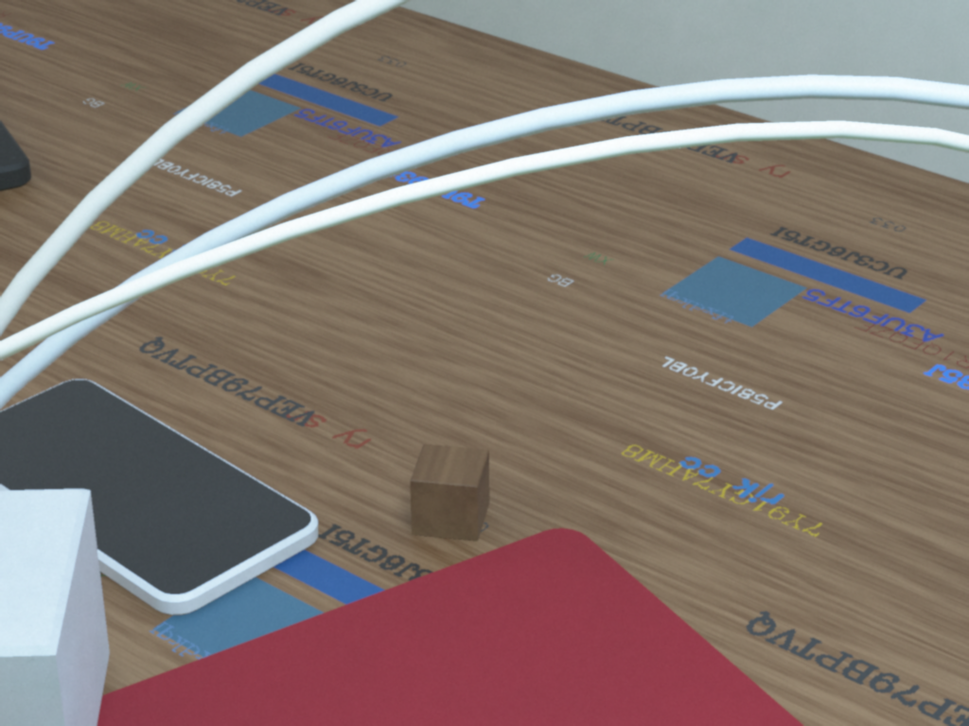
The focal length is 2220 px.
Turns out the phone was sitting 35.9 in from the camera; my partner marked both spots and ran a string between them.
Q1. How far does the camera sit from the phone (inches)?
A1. 35.9 in

